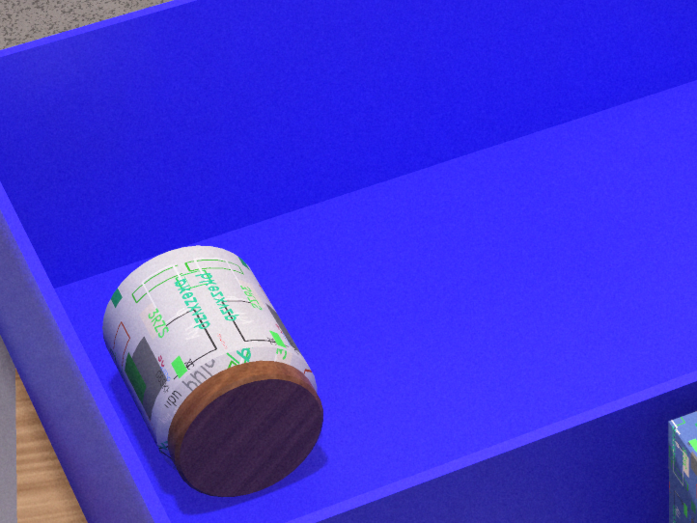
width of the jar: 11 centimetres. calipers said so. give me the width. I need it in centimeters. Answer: 11
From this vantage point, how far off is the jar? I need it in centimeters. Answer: 162
